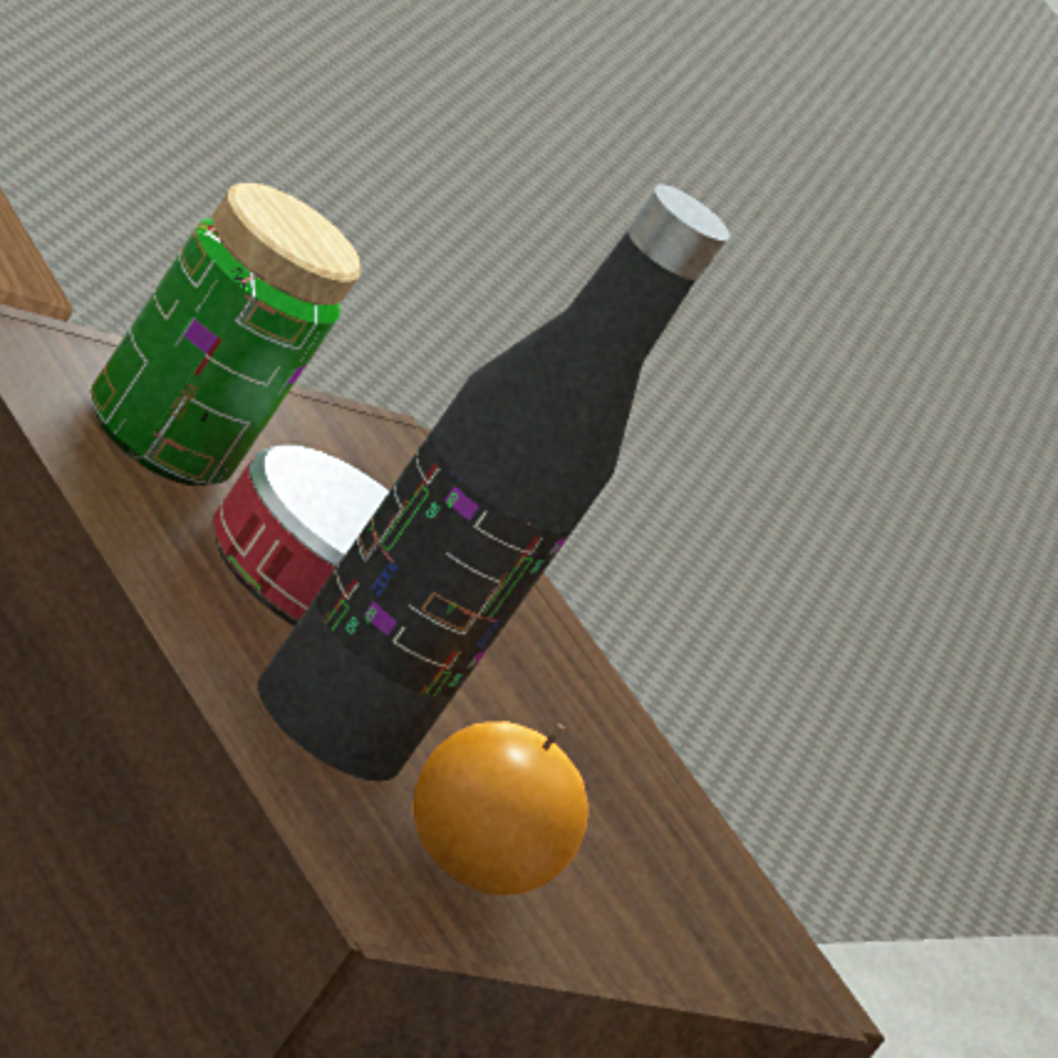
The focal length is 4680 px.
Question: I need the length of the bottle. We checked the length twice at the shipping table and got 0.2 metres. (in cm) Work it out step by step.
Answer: Physical size = 20.0 cm (as stated)
No estimate is needed, so the answer is 20.0 cm.
